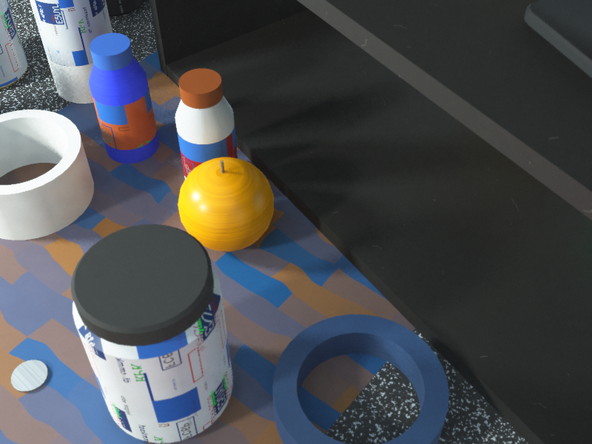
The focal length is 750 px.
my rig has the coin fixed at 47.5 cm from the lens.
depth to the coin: 47.5 cm
